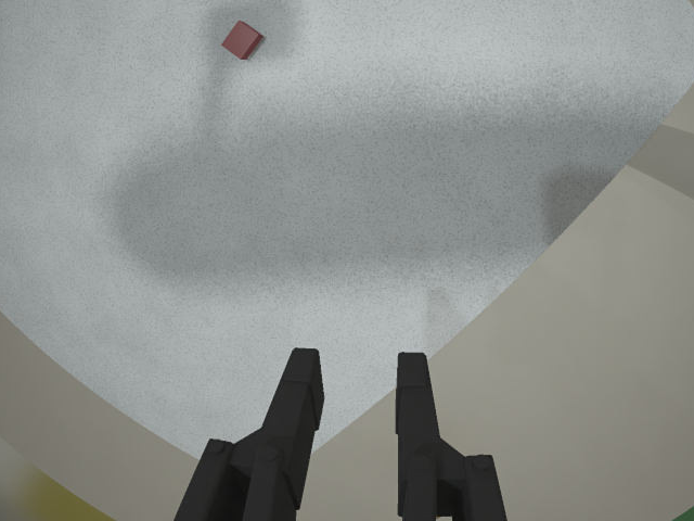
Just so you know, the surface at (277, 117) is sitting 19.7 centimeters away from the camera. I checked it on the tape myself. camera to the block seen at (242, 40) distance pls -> The camera is 17.2 centimeters from the block seen at (242, 40).
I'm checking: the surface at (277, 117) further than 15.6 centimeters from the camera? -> yes
